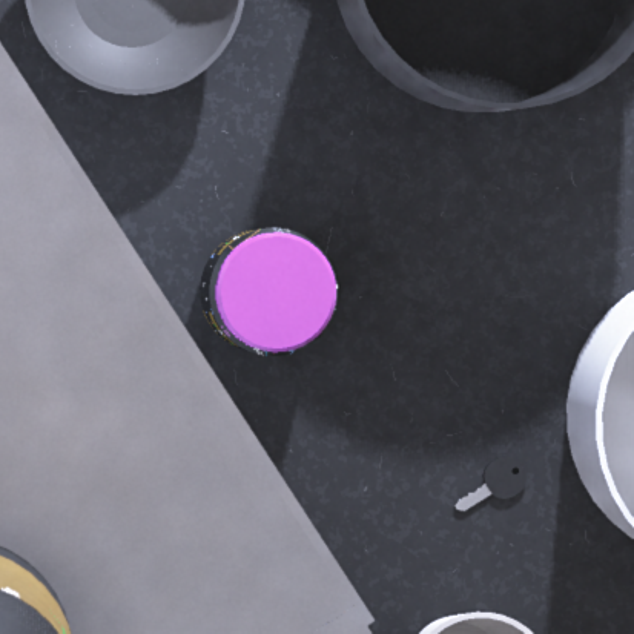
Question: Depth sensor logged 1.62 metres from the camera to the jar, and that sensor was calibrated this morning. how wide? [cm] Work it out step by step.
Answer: Depth ≈ 162.0 cm (from the question)
Opposite edges: (200, 292), (336, 292)
Size in the image = 336 − 200 = 136 px
Focal length ≈ 3070 px
True size = depth × size in the image ÷ focal length = 162.0 × 136 ÷ 3070 = 7.2 cm
